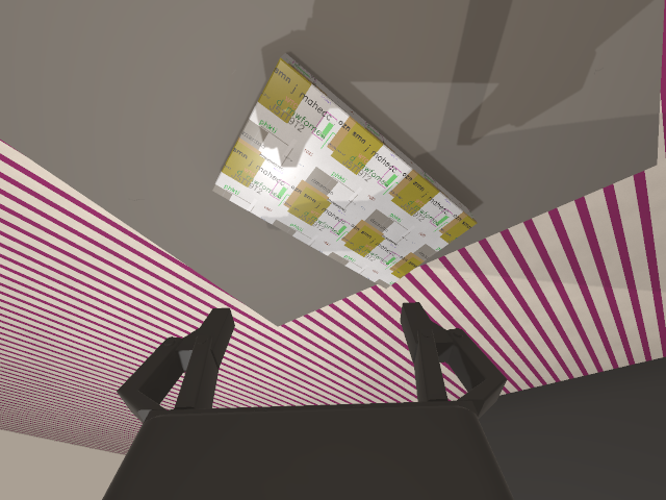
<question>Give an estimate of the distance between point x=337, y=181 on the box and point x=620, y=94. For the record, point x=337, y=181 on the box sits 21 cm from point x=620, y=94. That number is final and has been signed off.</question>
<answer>21 cm</answer>
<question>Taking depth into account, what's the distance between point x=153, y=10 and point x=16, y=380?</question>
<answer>roughly 77.3 cm</answer>
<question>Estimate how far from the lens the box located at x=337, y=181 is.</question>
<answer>roughly 22.3 cm</answer>
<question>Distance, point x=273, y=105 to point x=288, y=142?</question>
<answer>roughly 2.6 cm</answer>
